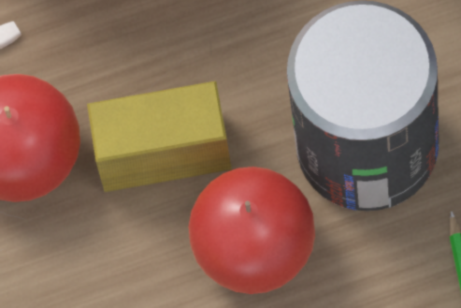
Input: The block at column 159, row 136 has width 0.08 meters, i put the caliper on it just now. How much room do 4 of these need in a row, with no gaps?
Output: 0.32 meters
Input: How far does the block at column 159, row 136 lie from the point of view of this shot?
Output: 2.09 meters
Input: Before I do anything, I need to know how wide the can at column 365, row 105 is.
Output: 0.09 meters
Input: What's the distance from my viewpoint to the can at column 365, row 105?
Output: 2.01 meters
